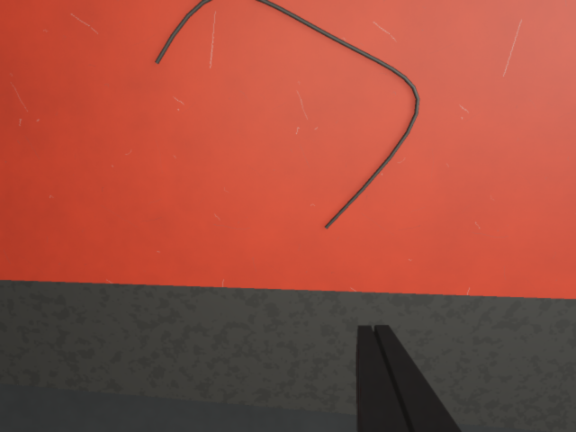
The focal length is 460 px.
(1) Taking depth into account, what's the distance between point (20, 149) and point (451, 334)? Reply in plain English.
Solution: Around 15.5 in.
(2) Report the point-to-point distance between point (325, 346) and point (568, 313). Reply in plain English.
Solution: Somewhere around 8.5 in.
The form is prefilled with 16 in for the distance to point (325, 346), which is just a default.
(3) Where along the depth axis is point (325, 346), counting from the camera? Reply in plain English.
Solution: Its depth is about 16.7 in.
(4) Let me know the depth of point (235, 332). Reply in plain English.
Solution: Approximately 16.6 in.
